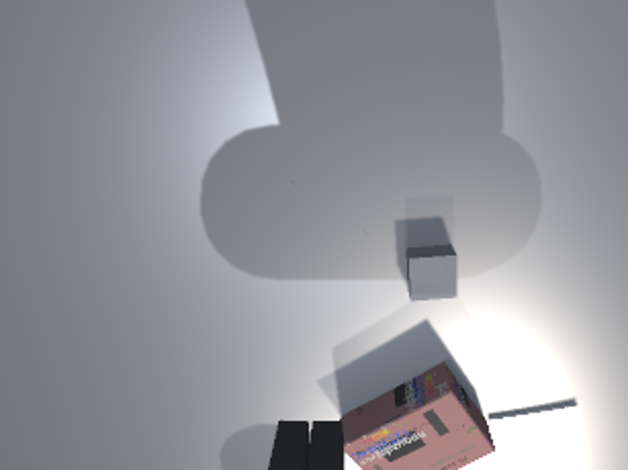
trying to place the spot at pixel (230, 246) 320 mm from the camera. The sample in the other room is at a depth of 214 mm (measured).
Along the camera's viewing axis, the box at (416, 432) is 250 mm out.
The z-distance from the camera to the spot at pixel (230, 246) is 250 mm.
